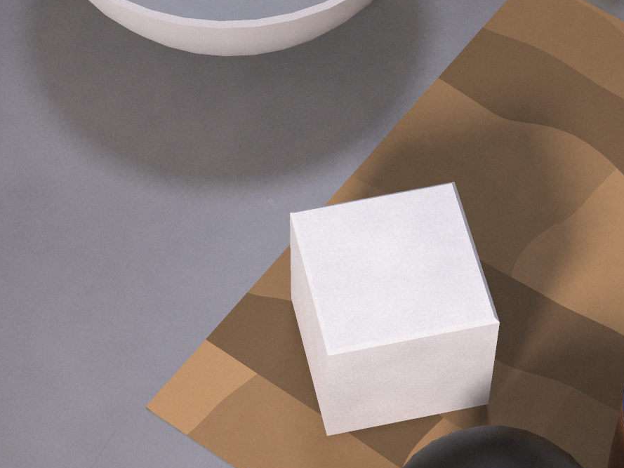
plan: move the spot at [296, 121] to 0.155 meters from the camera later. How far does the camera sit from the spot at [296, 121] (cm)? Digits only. 73.7
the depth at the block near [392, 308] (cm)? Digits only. 63.5
